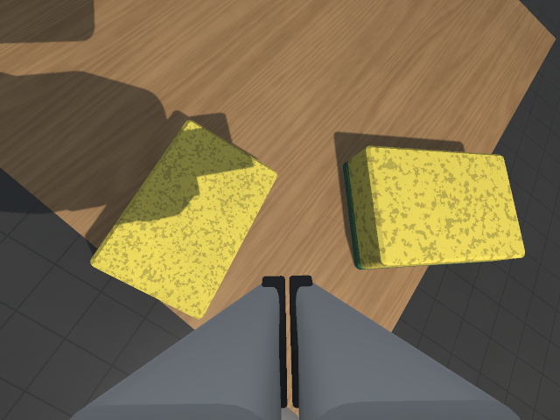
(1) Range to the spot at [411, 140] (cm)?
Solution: 26.7 cm or so.
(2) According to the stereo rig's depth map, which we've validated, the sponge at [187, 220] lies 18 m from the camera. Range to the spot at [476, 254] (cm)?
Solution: Roughly 21.9 cm from the viewpoint.
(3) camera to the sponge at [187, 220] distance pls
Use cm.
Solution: That 18 m doesn't fit this picture. I'd estimate 17.6 cm.
